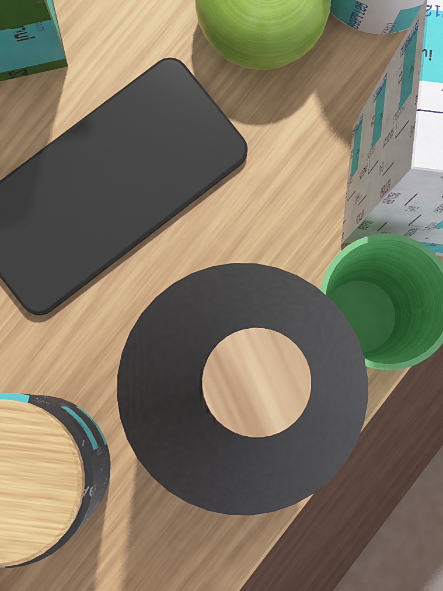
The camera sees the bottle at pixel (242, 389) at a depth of 29 cm.
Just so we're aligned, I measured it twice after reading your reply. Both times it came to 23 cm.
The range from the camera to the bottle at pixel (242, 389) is 23 cm.
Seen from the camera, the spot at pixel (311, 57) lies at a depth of 49 cm.
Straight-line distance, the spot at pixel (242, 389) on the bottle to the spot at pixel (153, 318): 6 cm.
